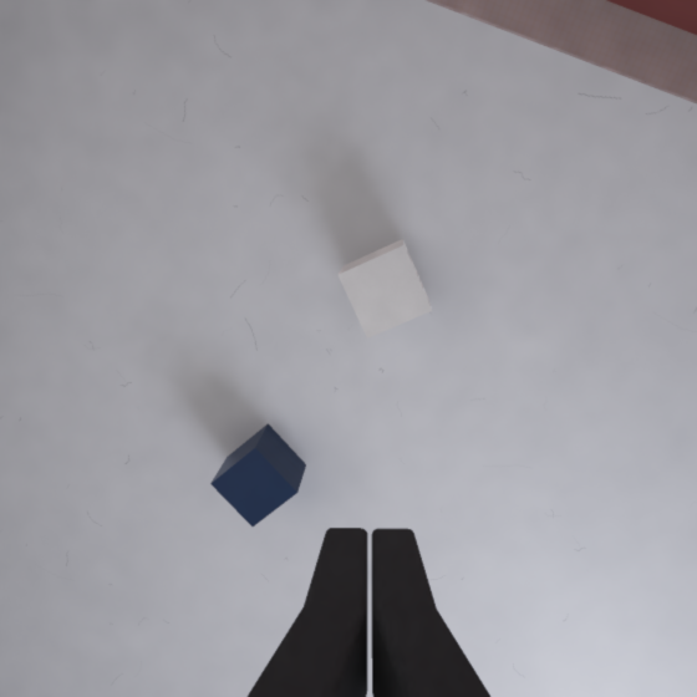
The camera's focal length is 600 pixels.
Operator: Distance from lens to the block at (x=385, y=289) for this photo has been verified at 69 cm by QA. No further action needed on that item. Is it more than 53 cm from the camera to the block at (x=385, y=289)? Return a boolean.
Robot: true
